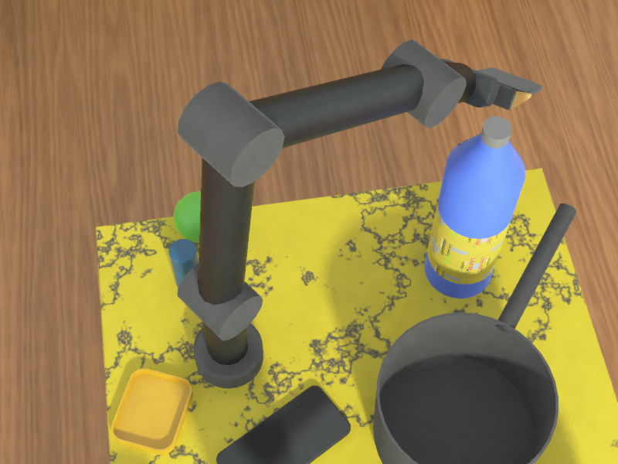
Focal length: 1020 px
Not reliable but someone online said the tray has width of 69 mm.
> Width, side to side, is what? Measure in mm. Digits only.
80
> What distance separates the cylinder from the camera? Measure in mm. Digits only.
1238
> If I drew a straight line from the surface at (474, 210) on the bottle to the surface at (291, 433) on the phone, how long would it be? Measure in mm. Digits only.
342
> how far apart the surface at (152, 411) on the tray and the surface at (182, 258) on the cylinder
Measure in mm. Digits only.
187
